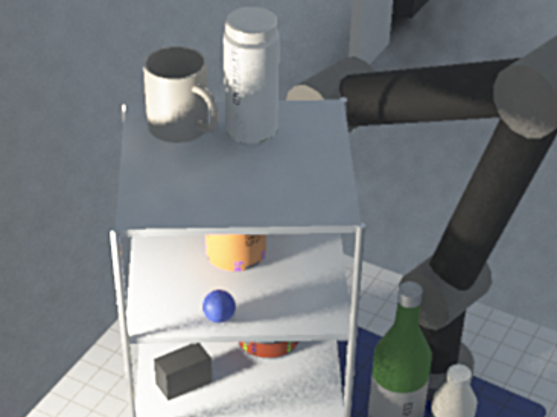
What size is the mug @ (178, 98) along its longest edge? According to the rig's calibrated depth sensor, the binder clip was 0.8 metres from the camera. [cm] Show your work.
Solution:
Depth ~ 146.5 cm
Edge pixels: (177, 45), (185, 141)
Size in the image = sqrt((185 - 177)**2 + (141 - 45)**2) = 96 px
Focal length ~ 1260 px
Actual size = depth * size in the image / focal length = 146.5 * 96 / 1260 = 11.2 cm
